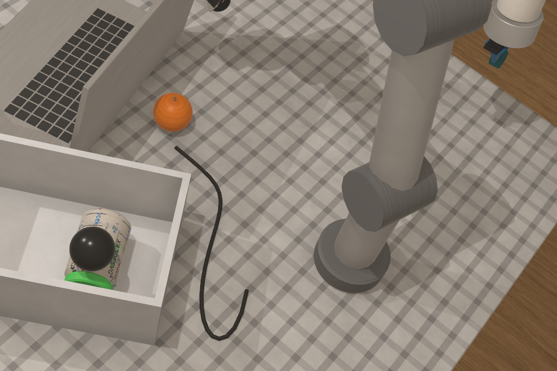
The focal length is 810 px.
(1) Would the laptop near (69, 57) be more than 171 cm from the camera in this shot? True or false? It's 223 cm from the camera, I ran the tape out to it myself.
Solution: true
